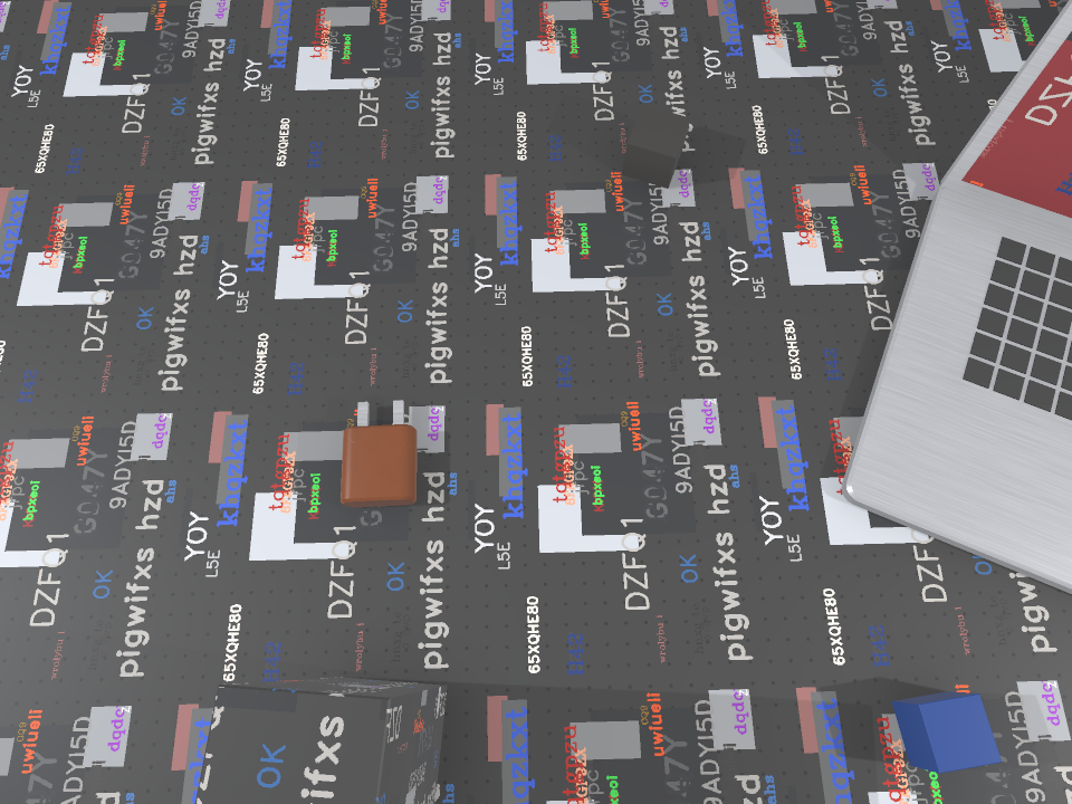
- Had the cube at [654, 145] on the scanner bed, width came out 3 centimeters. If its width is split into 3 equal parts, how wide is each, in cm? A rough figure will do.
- 1 centimeter
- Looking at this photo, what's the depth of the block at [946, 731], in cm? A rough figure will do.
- About 32 centimeters
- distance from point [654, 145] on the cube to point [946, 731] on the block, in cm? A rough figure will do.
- About 32 centimeters
